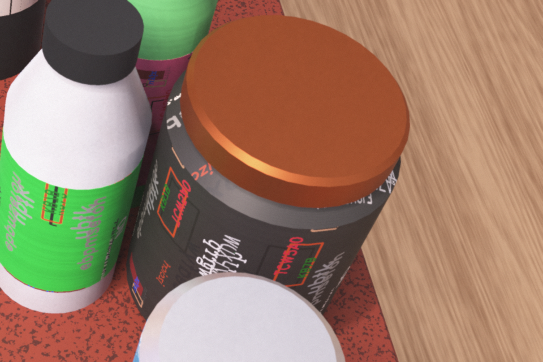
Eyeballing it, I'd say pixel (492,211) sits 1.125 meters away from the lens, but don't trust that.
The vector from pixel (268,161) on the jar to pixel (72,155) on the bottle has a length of 0.064 meters.
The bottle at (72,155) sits 0.326 meters from the camera.
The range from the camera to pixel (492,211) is 1.42 meters.
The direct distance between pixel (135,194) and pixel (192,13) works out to 0.1 meters.
